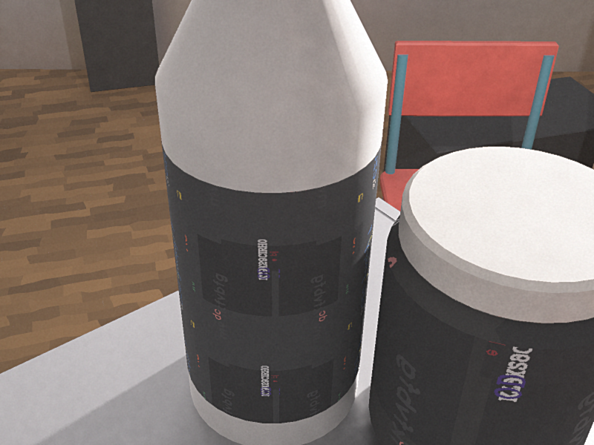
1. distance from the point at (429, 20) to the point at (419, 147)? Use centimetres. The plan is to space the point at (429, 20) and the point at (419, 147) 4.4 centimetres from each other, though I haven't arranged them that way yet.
I'd say 127.4 centimetres.
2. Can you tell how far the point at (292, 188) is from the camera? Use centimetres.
19.6 centimetres.
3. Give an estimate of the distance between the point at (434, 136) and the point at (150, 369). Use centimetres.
approx 226.1 centimetres
